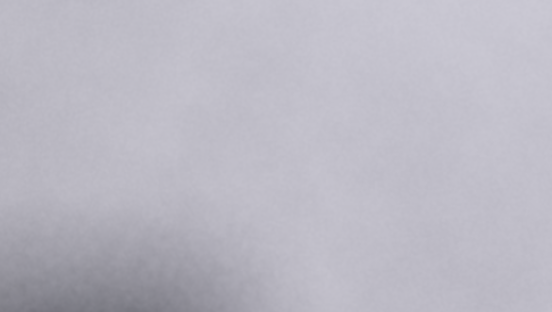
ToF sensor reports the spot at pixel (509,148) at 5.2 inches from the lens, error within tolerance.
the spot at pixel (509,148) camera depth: 5.2 inches
